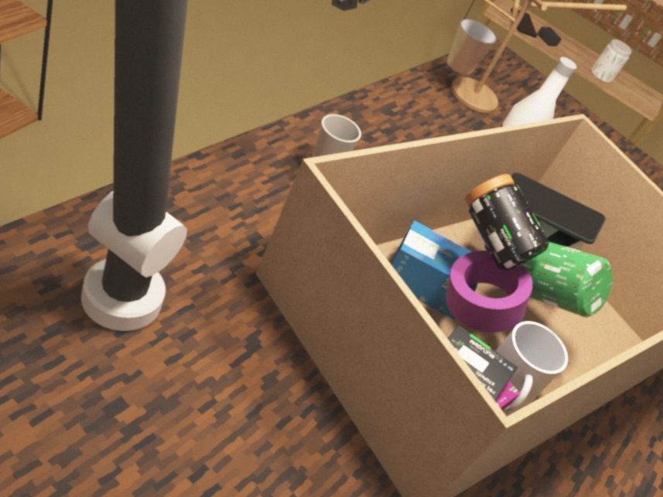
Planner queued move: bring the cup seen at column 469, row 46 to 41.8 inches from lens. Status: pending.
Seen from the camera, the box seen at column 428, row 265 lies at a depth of 42.6 inches.
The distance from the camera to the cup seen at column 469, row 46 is 58 inches.
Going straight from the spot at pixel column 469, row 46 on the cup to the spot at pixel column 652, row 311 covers 24.8 inches.
